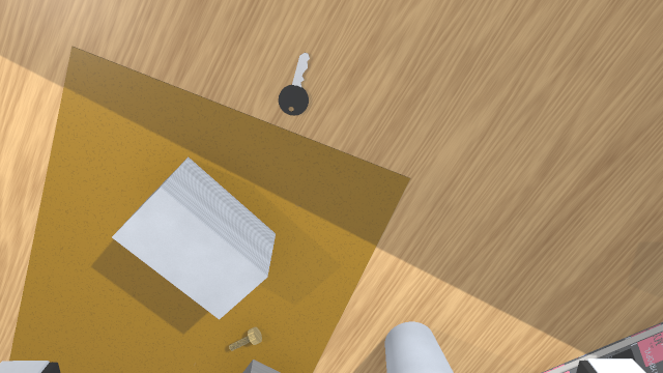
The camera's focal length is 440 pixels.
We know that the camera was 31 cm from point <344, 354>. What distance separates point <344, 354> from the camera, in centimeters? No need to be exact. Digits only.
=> 31
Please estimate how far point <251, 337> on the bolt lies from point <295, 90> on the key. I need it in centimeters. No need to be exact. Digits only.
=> 16
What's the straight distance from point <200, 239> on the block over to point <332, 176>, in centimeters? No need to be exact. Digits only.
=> 8
